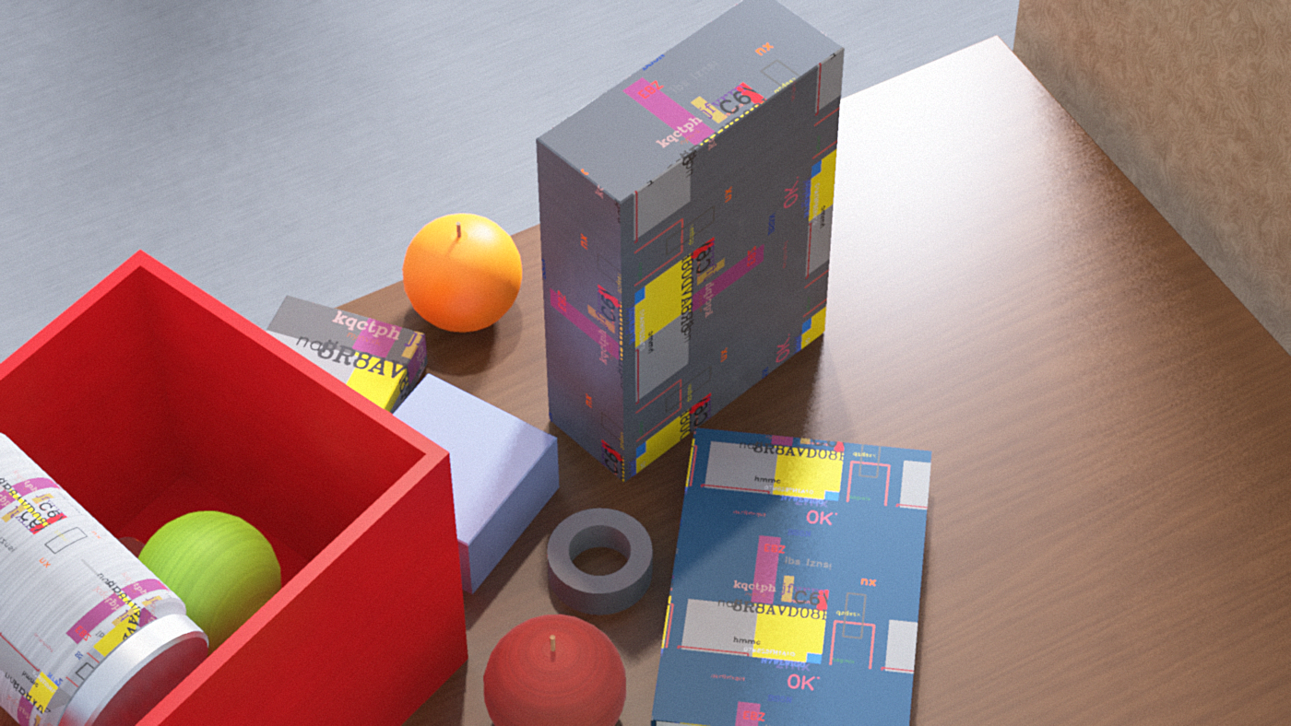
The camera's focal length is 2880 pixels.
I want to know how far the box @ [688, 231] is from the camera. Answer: Approx. 142 centimeters.
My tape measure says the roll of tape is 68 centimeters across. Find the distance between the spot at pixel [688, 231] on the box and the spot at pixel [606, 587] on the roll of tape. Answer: Approx. 19 centimeters.
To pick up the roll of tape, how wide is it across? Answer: It looks closer to 5 centimeters, so I'd double-check that 68 centimeters.
